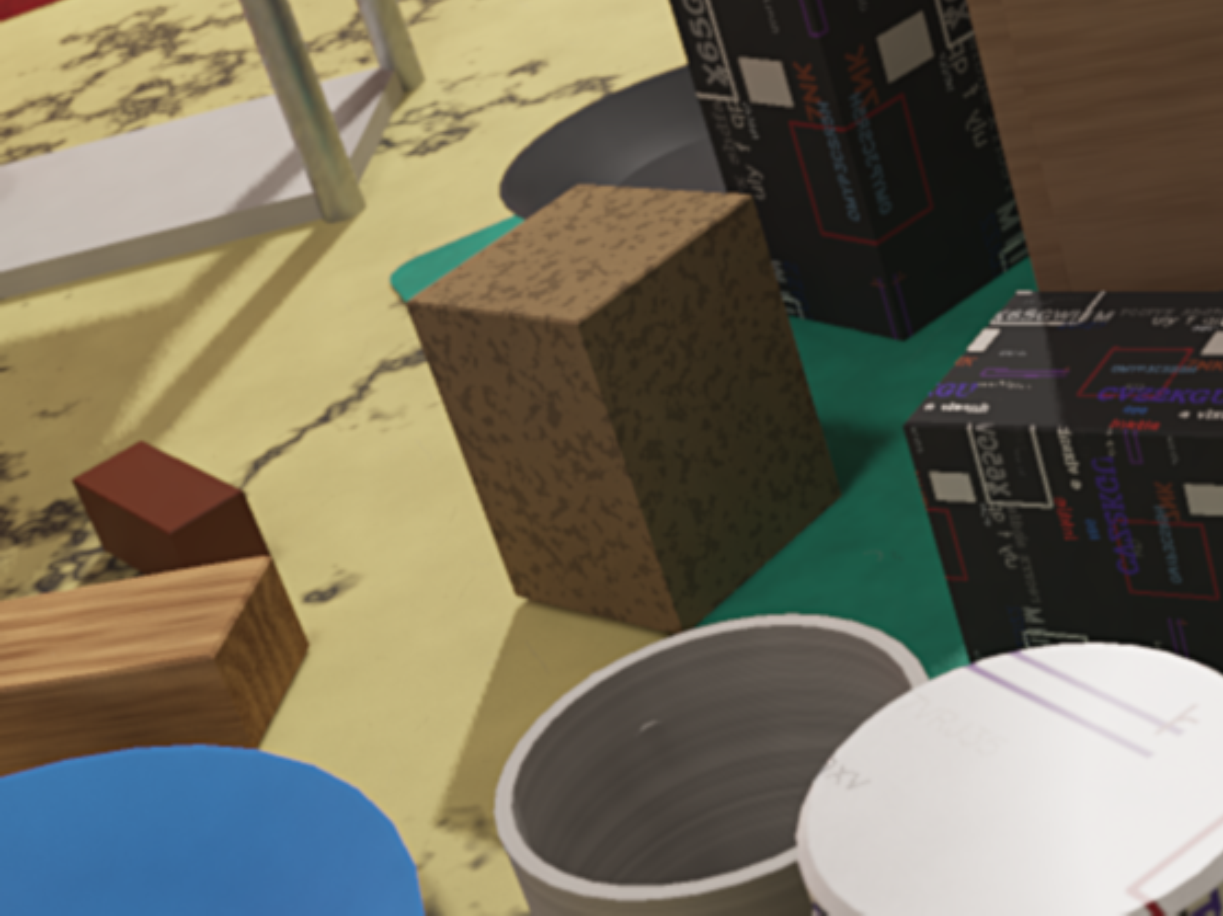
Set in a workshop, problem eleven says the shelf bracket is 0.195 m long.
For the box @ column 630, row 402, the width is 0.095 m.
